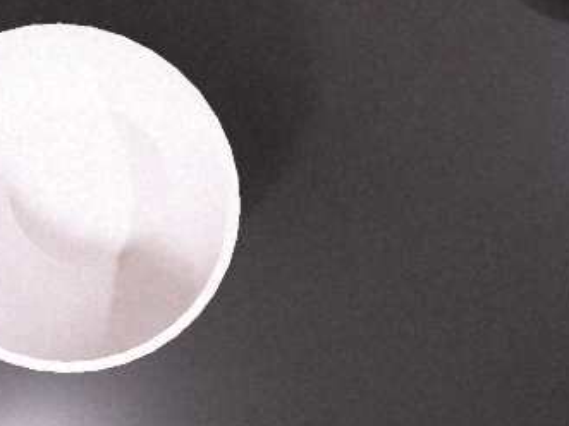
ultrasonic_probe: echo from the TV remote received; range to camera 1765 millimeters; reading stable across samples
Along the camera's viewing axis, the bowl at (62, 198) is 241 millimeters out.
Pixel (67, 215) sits 242 millimeters from the camera.
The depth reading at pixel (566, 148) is 246 millimeters.
